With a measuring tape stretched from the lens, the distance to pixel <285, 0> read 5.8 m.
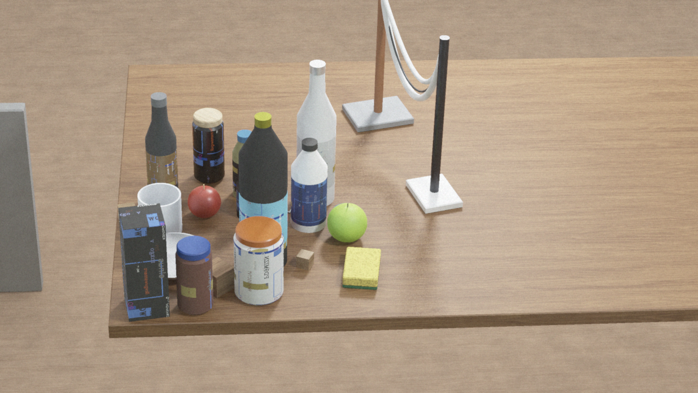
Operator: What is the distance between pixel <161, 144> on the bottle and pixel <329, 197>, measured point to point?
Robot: 0.35 m
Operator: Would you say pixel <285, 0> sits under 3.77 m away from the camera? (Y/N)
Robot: N
